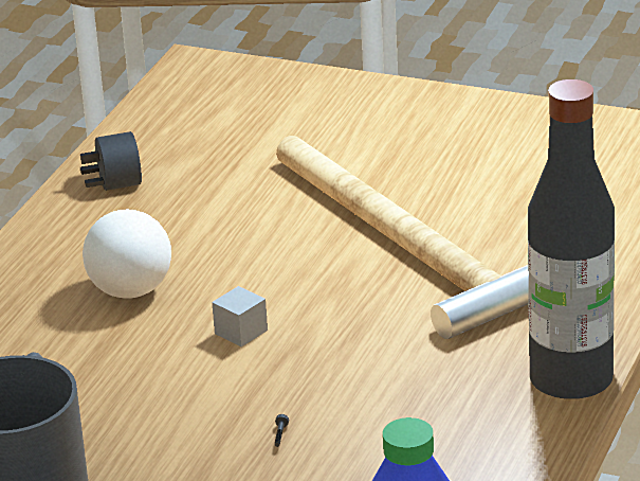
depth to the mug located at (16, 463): 1.69 m
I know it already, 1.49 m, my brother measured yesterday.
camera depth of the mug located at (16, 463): 1.49 m
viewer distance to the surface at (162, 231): 1.72 m
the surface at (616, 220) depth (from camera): 1.79 m
